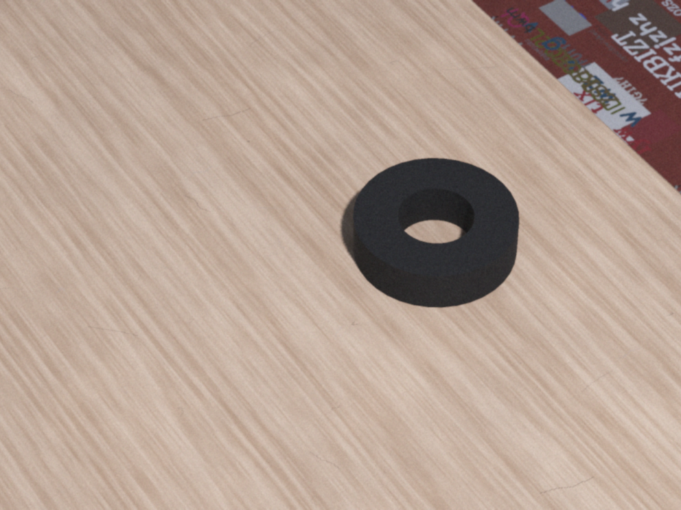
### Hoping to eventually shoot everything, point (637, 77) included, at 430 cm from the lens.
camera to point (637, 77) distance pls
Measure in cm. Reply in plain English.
Depth: 201.1 cm.

